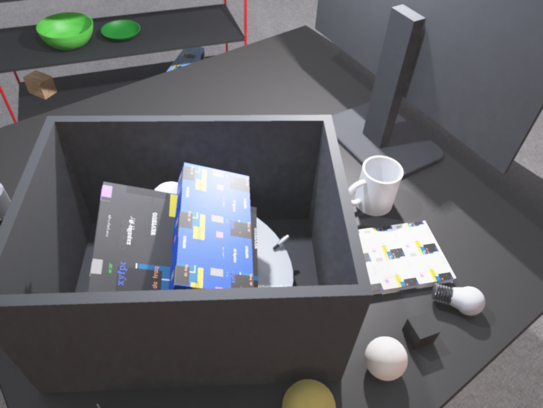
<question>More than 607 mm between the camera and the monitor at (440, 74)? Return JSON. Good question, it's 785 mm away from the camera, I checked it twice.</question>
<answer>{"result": true}</answer>
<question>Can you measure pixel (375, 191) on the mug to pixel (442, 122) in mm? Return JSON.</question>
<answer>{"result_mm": 171}</answer>
